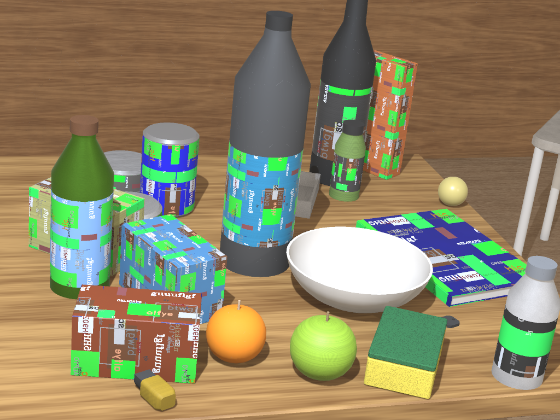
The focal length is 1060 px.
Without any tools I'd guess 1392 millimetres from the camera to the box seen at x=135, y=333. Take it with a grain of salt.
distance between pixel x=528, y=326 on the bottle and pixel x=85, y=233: 479 millimetres
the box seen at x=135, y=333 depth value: 1030 millimetres
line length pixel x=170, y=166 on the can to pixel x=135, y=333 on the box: 381 millimetres
